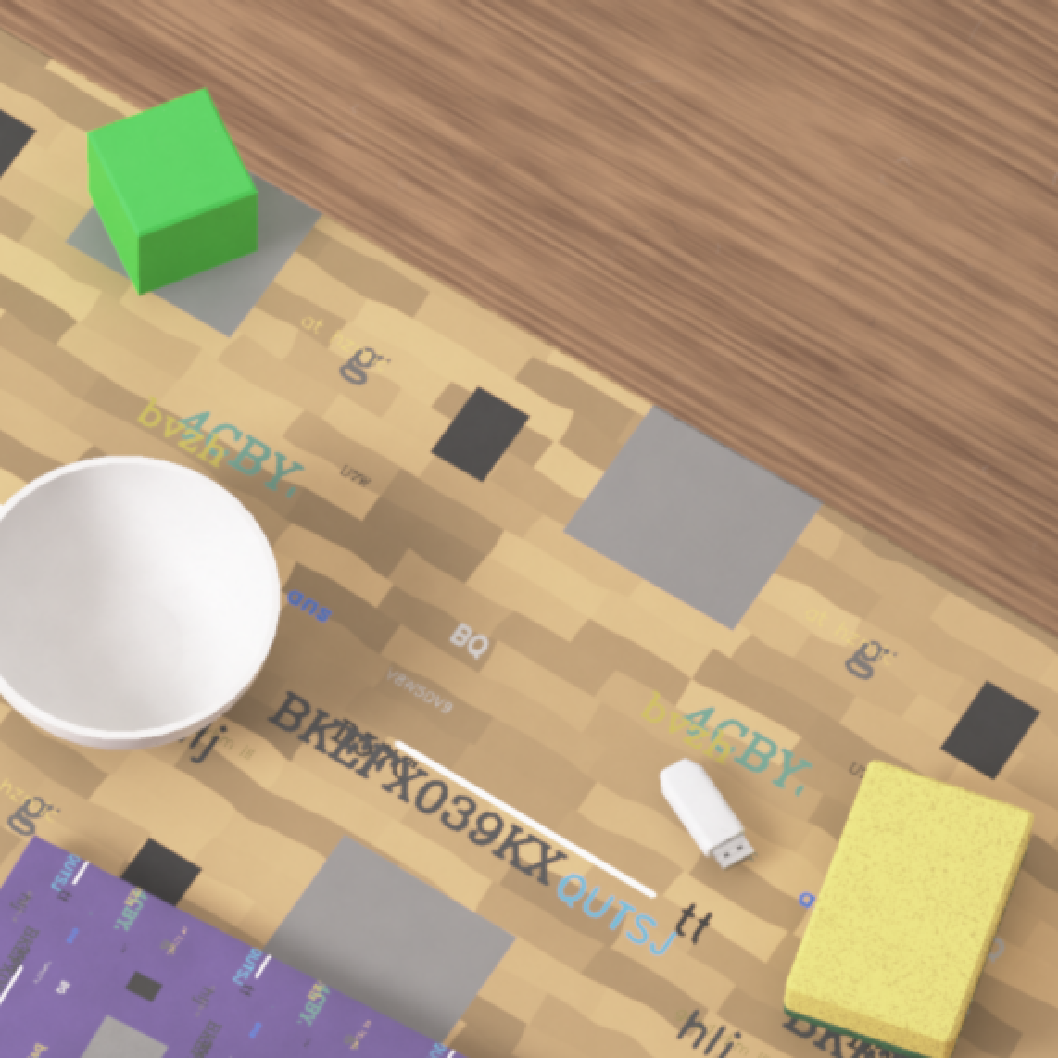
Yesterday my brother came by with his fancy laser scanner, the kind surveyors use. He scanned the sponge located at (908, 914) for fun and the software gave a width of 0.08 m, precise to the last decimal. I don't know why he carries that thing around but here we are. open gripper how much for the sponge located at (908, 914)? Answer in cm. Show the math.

True size = 8.0 cm (as stated)
There's nothing to calculate: the width is 8.0 cm.
